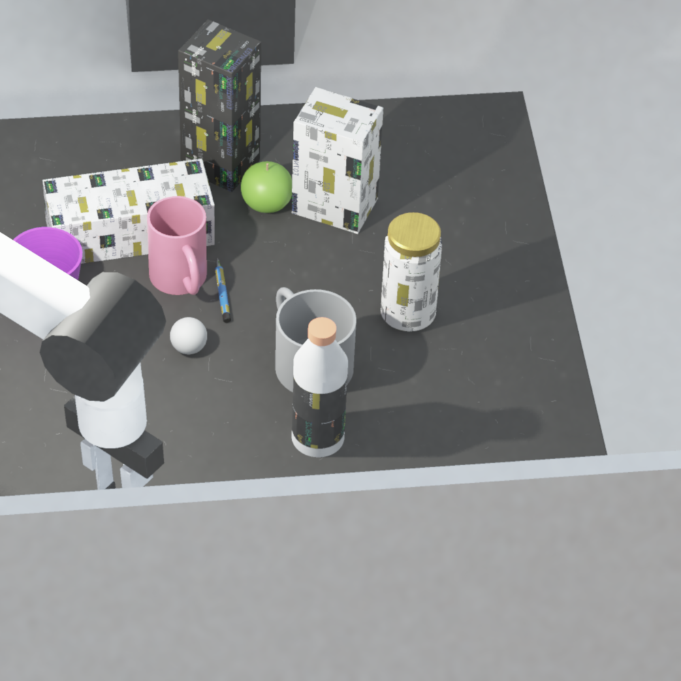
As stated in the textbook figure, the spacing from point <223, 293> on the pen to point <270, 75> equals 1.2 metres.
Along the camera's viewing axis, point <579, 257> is 3.2 metres out.
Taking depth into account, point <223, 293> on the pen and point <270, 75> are 1.2 metres apart.
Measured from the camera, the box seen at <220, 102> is 2.3 metres away.
